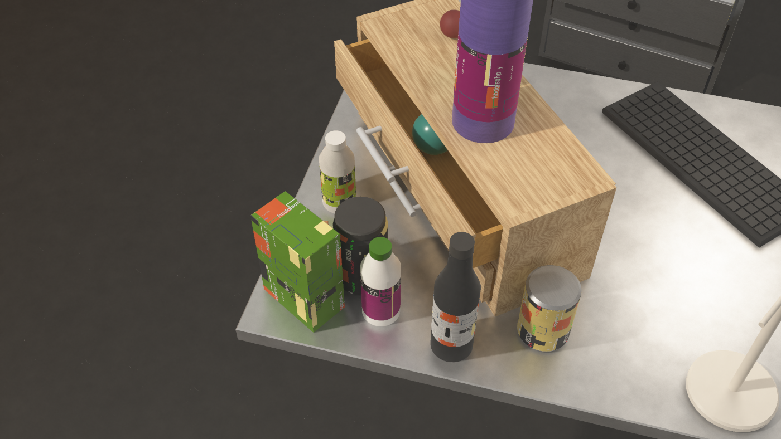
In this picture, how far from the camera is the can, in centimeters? about 115.6 centimeters
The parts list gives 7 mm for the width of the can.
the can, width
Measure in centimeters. 7 mm can't be right. It looks like about 7 centimeters.
